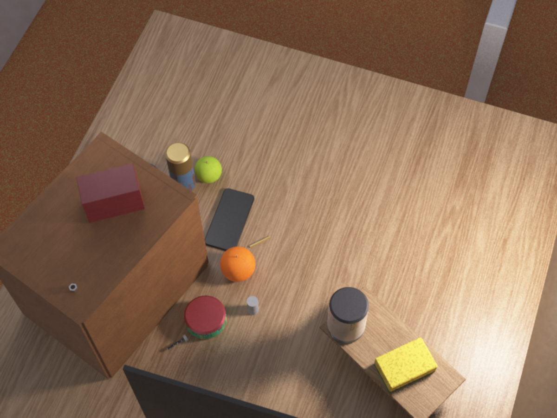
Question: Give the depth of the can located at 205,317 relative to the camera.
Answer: around 1.89m

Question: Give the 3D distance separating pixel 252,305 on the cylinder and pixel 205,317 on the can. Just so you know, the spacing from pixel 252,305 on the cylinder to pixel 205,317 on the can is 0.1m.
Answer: 0.1m

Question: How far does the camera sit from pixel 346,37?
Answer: around 3.44m

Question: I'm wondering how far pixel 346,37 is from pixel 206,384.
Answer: around 1.89m

